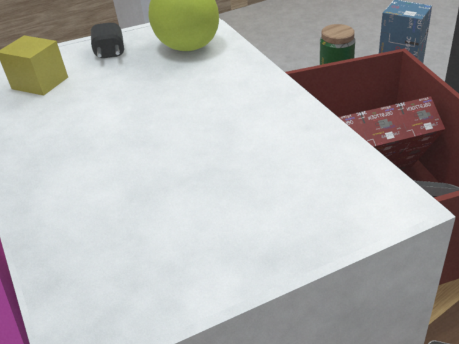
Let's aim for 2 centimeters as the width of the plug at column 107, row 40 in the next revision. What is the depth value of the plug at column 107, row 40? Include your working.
True span ≈ 3.3 cm
Endpoints: (91, 42), (122, 38)
Apparent span = √((122 - 91)² + (42 - 38)²) = 31 px
Focal length ≈ 550 px
Depth = focal length × true span / apparent span = 550 × 3.3 / 31 = 58.5 cm
